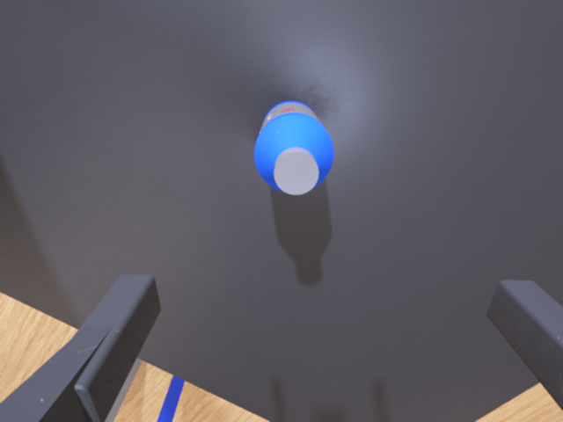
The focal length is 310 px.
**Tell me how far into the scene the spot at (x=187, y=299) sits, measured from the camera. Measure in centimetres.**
44.6 cm

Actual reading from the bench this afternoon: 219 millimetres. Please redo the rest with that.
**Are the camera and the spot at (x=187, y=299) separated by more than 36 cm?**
no

